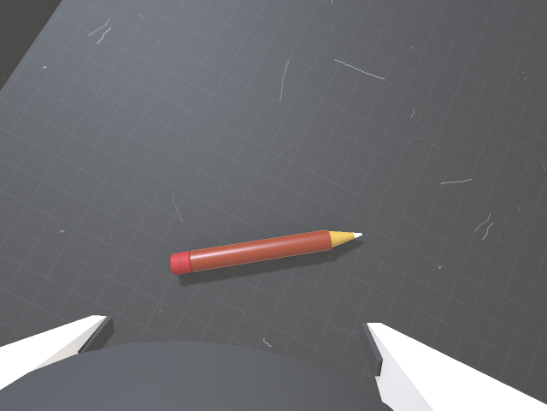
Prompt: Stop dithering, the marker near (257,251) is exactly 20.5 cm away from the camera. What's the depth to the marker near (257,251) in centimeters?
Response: 20.5 cm

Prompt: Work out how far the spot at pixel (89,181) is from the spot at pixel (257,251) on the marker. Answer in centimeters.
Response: About 13.4 cm

